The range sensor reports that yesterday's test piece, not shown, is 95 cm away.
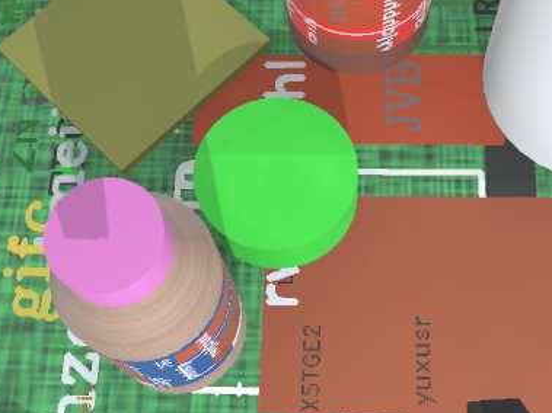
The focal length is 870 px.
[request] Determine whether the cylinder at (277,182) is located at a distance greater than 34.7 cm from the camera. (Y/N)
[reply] N.
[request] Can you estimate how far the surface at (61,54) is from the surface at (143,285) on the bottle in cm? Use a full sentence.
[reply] As the crow flies, the surface at (143,285) on the bottle to the surface at (61,54) is 16.3 cm.
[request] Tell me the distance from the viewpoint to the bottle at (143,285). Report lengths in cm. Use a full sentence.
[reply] The distance between the lens and the bottle at (143,285) is 21.1 cm.
